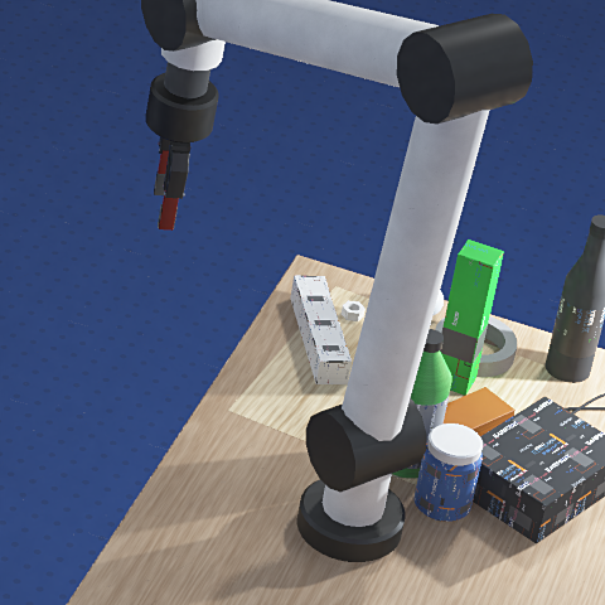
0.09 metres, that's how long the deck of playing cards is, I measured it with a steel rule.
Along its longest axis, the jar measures 0.11 metres.
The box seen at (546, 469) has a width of 0.15 metres.
